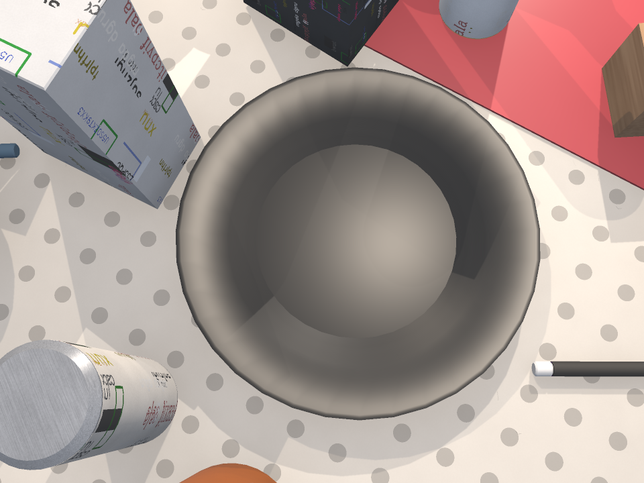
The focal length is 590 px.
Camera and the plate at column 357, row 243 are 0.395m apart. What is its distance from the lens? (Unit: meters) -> 0.395m
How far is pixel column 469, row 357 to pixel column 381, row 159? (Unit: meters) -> 0.144m
